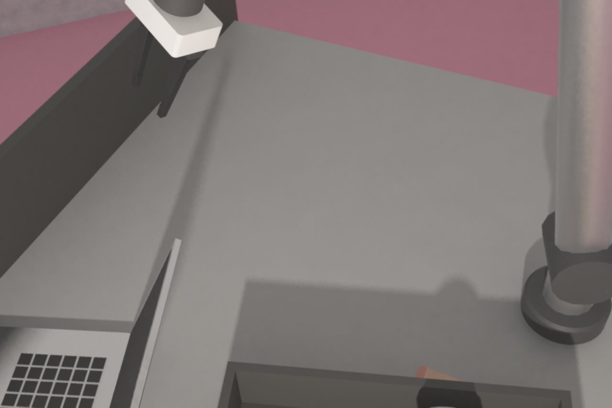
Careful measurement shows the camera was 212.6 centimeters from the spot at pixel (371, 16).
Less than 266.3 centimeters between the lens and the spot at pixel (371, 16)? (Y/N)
Y

